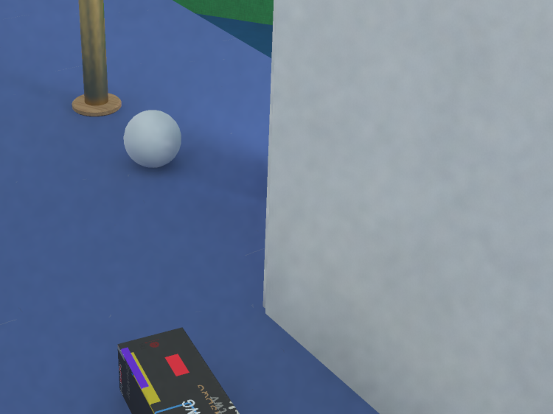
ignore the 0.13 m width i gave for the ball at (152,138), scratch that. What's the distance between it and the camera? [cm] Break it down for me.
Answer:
Physical size ≈ 5.5 cm
Opposite edges: (124, 138), (181, 138)
Size in pixels = 181 - 124 = 57 px
Focal length ≈ 900 px
Depth = focal length × physical size / size in pixels = 900 × 5.5 / 57 = 86.8 cm
